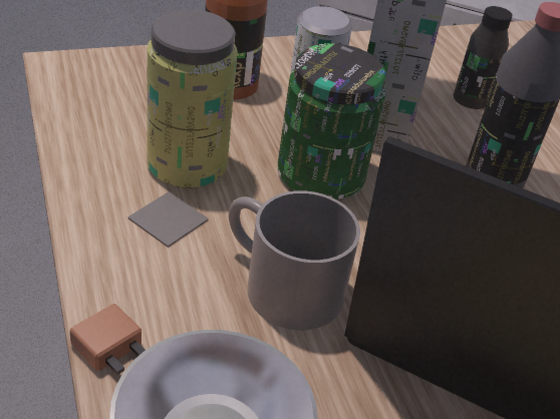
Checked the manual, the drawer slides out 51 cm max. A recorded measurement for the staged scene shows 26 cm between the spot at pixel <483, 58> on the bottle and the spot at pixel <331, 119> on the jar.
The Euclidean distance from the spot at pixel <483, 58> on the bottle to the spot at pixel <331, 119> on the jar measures 26 cm.
